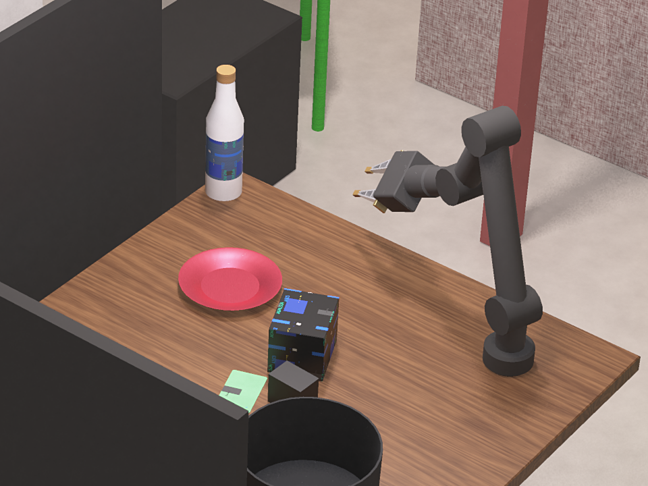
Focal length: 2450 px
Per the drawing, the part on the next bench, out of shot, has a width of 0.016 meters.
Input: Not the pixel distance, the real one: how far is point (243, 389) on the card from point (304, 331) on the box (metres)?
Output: Around 0.12 meters, point to point.
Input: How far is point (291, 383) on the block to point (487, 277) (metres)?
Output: 1.57 meters
